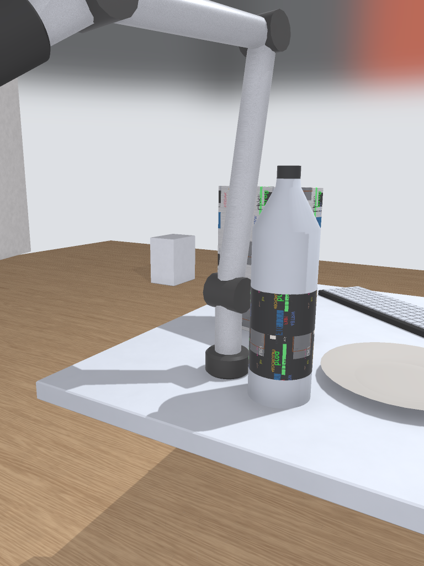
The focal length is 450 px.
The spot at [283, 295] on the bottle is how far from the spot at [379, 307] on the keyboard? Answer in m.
0.546
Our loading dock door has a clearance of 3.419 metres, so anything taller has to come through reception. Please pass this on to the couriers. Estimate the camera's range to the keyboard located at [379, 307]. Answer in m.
1.026
